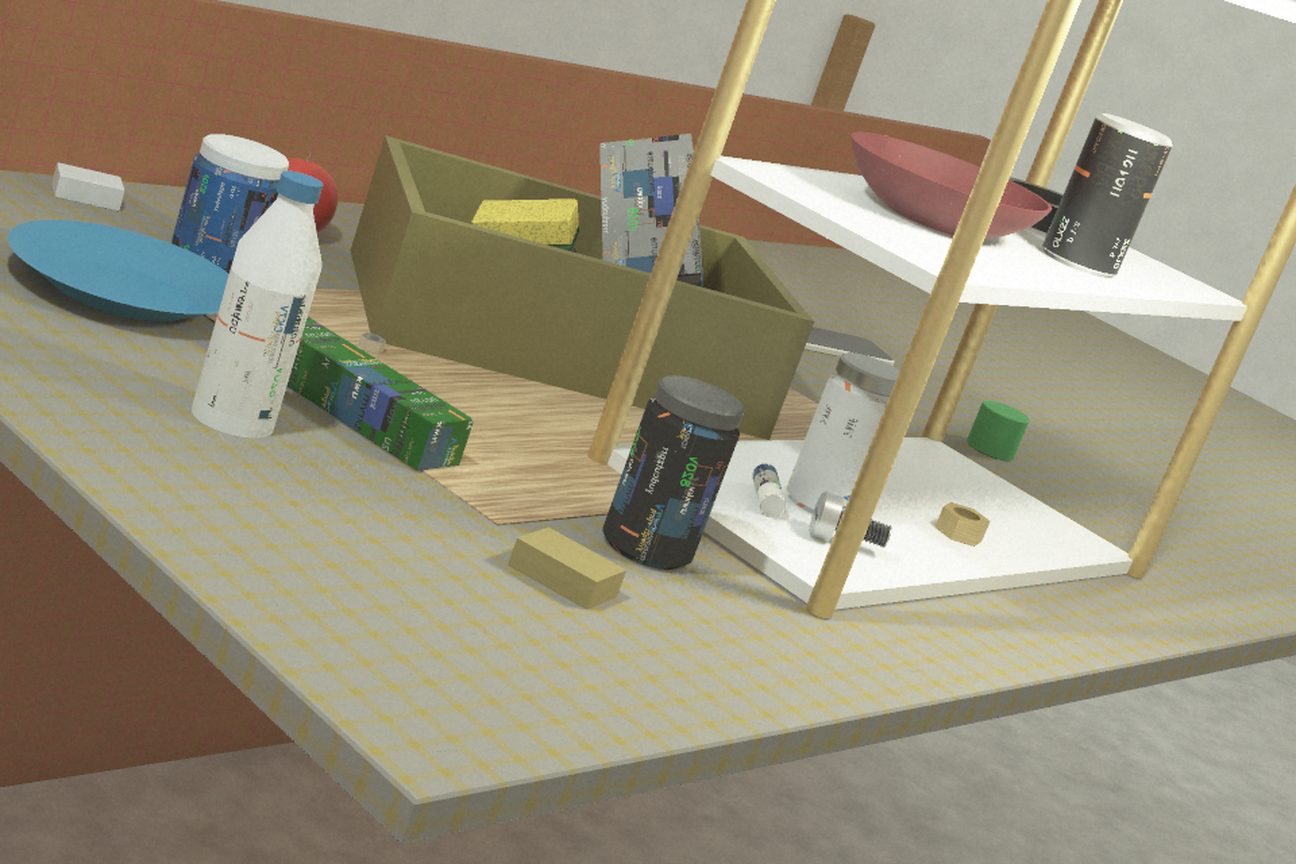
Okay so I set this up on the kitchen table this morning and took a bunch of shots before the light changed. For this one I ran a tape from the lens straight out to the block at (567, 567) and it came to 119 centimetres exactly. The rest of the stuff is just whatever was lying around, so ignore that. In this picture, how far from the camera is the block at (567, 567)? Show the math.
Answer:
Depth = 119.0 cm (given)
No estimate is needed, so the answer is 119.0 cm.
